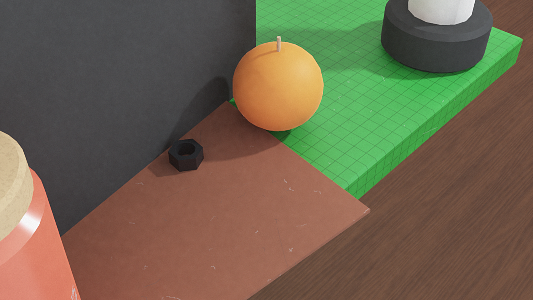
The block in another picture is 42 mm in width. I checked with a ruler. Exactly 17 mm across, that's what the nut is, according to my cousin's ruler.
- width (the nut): 17 mm
